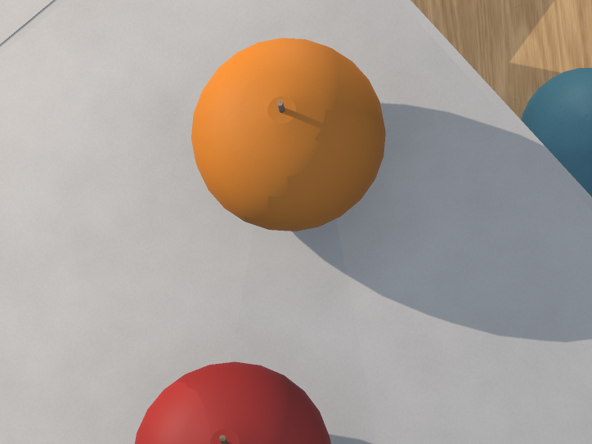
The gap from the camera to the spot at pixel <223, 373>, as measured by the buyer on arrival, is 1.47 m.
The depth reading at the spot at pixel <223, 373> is 1.47 m.
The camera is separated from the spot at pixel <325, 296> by 1.53 m.
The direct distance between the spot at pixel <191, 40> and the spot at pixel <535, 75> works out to 0.3 m.
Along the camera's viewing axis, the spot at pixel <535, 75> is 1.82 m out.
